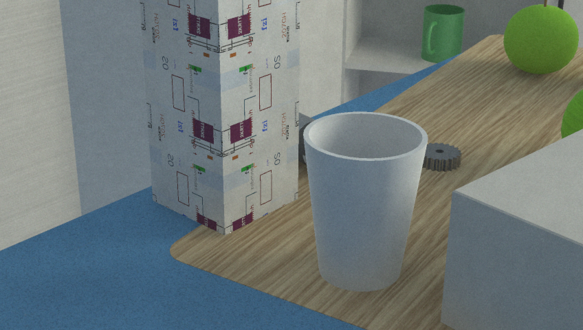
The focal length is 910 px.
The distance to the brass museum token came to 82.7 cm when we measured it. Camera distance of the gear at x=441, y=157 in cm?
66.3 cm

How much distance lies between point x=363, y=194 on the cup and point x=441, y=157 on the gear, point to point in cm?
19.4 cm

